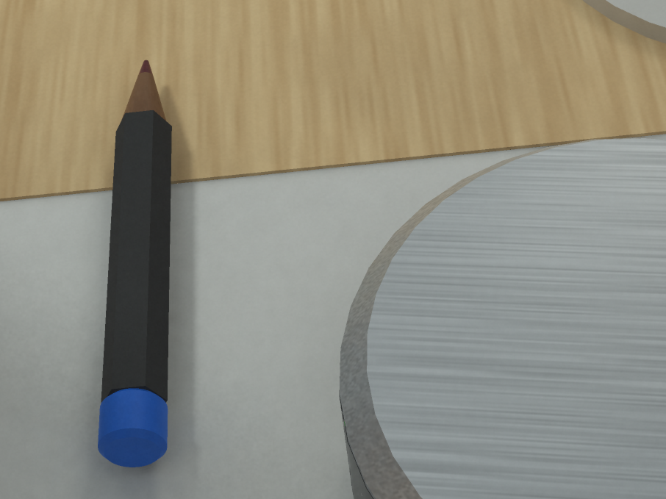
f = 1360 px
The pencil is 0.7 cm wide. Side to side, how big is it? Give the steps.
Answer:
Actual size ≈ 0.7 cm (your figure)
No estimate is needed, so the answer is 0.7 cm.
